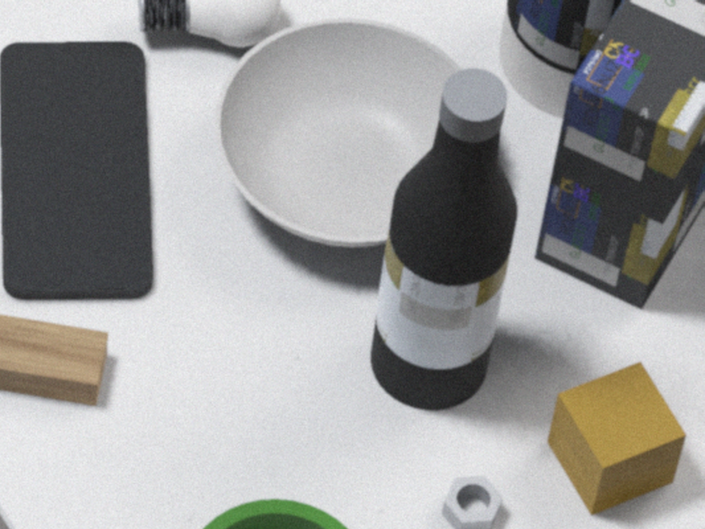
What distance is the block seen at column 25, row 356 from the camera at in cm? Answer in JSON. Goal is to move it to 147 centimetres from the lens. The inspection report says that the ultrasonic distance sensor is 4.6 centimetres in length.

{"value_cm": 206}

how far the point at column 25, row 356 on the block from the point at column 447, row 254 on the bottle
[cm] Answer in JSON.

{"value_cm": 23}

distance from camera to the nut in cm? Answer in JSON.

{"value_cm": 204}

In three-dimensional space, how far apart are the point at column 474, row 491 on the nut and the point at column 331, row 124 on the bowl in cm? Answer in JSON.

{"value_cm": 23}

